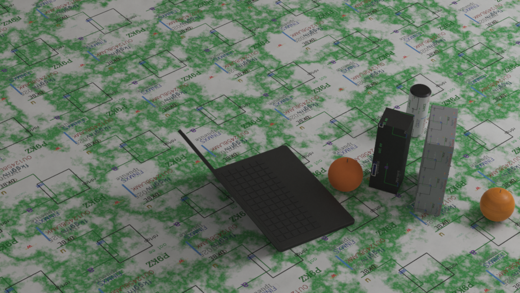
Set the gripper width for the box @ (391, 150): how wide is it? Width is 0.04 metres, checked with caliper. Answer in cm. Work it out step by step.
Physical size = 4.0 cm, as given
No estimate is needed, so the answer is 4.0 cm.
